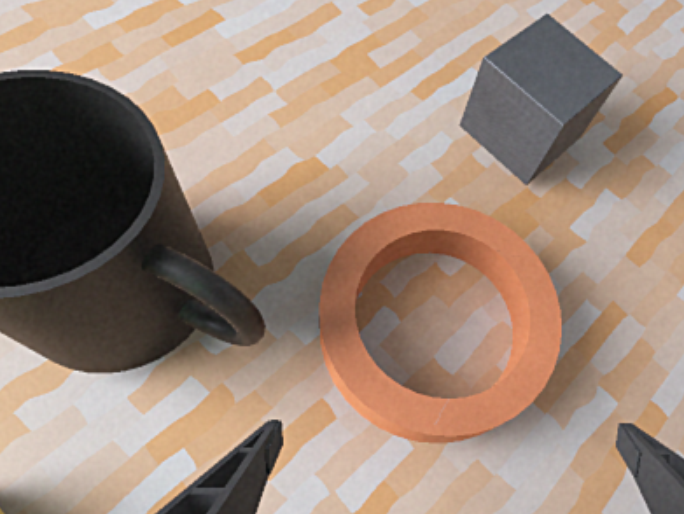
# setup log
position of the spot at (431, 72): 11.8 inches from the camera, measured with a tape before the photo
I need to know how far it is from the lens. 11.8 inches
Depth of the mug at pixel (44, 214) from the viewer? 9.3 inches
